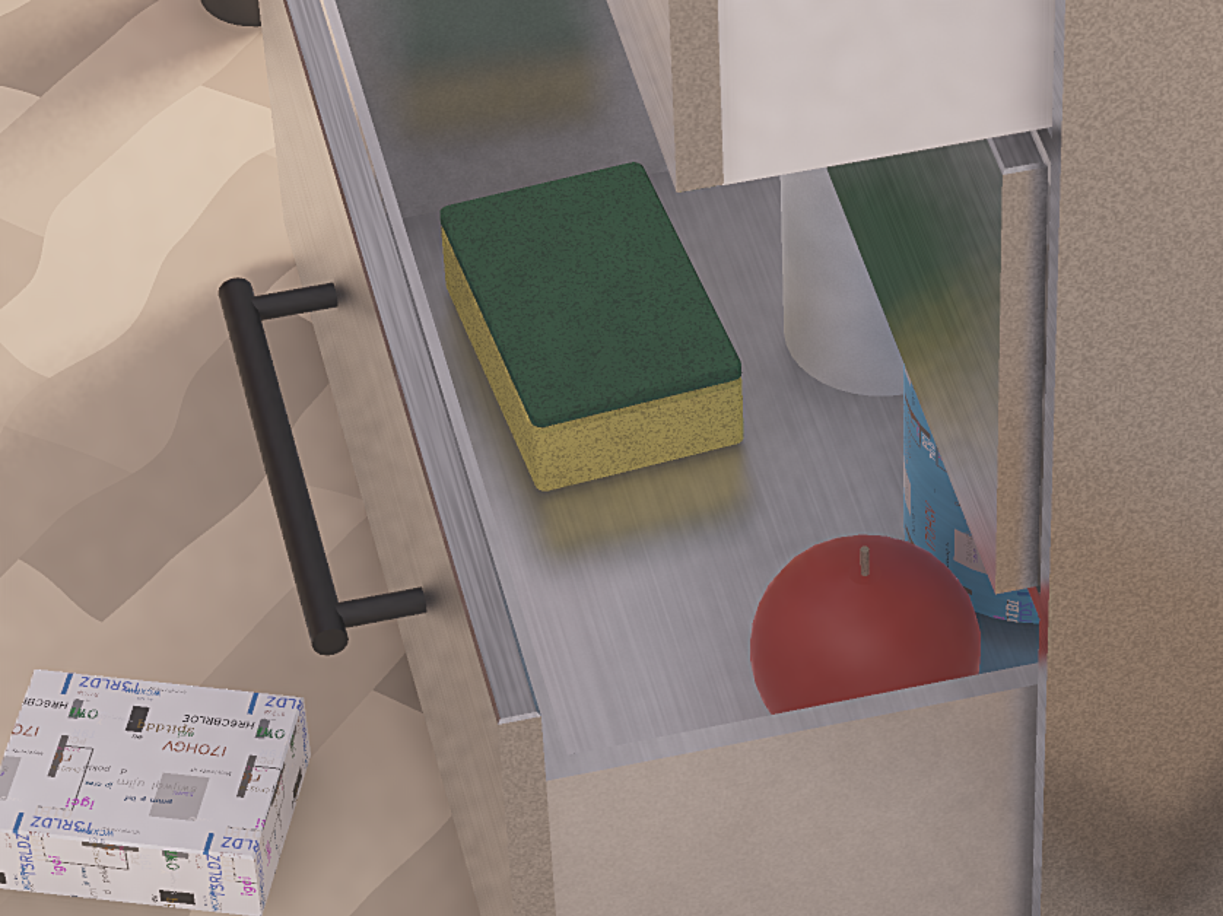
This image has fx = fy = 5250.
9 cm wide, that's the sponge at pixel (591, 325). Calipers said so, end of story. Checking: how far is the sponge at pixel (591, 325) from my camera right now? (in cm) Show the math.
Actual size = 9.0 cm (your figure)
Edge pixels: (484, 372), (697, 277)
Size in pixels = √((697 - 484)² + (372 - 277)²) = 233 px
Distance = focal length × actual size / size in pixels = 5250 × 9.0 / 233 = 202.8 cm
